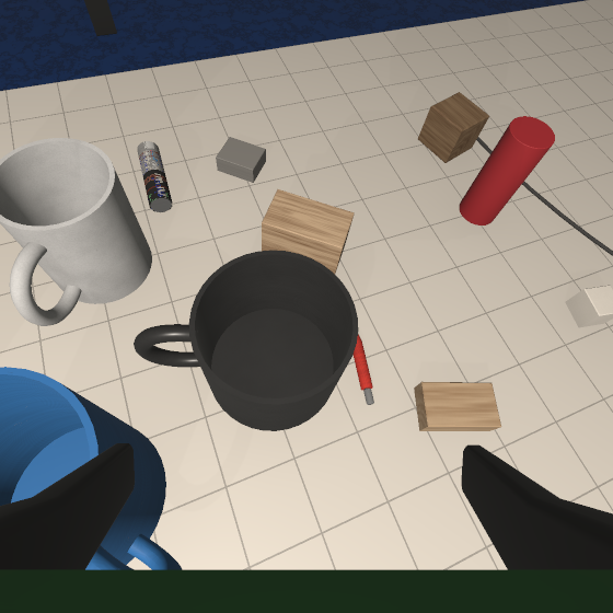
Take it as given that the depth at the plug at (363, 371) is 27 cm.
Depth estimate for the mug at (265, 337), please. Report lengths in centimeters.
27.9 cm
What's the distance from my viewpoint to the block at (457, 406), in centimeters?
25.6 cm
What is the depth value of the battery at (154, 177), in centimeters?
31.6 cm
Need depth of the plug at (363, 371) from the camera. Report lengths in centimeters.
27 cm
